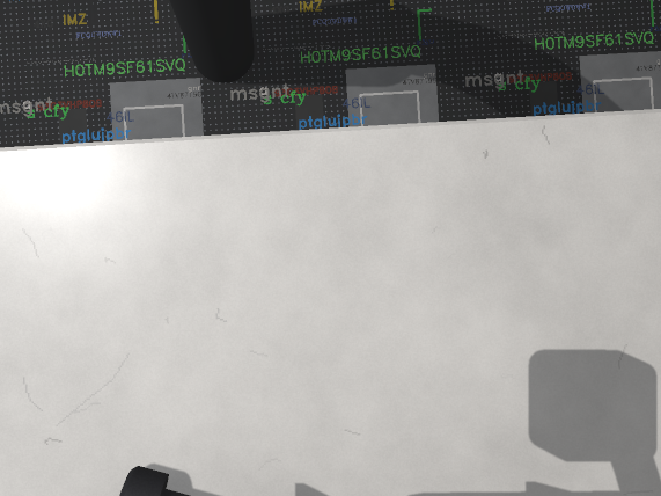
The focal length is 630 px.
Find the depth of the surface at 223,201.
About 27.2 centimetres

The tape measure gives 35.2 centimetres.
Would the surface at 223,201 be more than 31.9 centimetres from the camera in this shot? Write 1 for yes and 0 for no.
1

